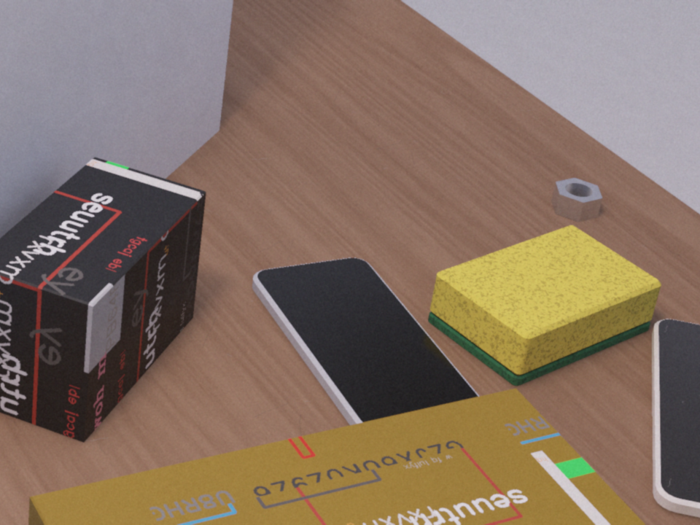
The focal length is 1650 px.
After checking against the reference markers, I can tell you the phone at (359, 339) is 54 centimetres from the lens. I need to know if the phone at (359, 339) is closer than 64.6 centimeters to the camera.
Yes.
